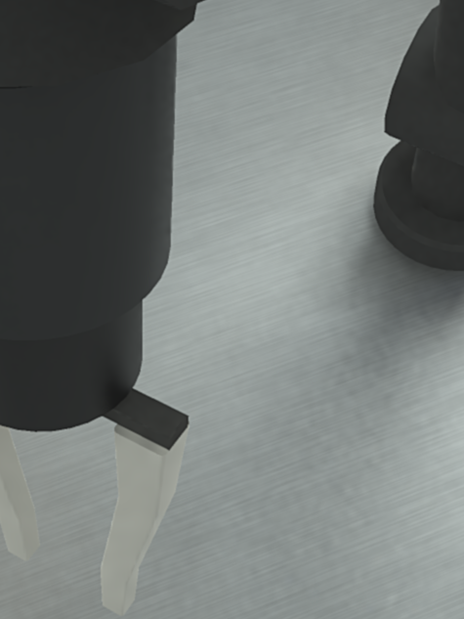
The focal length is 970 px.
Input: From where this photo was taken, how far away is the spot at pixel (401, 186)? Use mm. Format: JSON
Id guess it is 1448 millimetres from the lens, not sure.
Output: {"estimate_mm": 838}
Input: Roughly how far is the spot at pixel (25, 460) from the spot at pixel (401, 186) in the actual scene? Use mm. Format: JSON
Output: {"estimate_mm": 389}
